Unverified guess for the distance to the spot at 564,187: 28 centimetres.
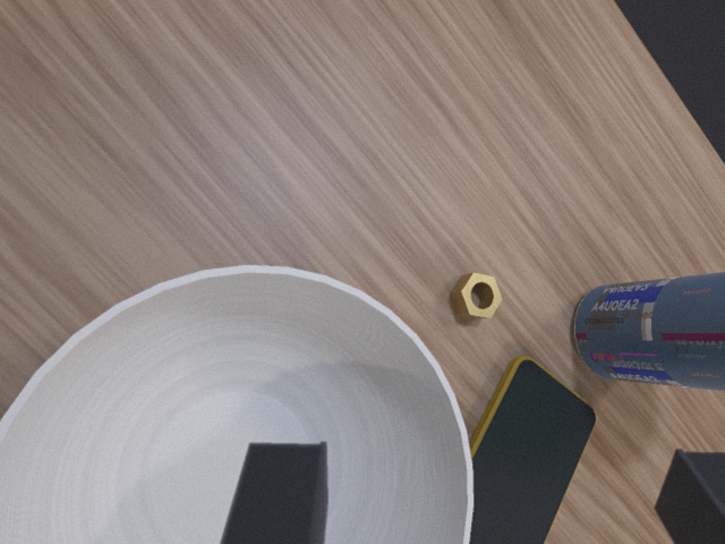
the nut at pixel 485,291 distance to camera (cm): 32.3
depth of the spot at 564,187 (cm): 36.5
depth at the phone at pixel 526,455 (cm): 31.8
